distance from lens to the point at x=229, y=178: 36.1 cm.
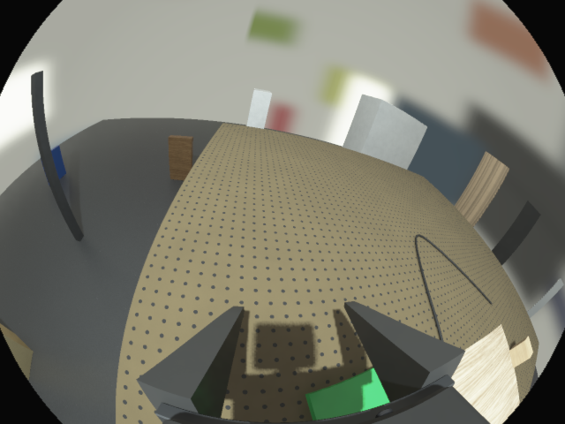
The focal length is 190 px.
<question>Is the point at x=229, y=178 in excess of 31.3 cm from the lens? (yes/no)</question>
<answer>yes</answer>
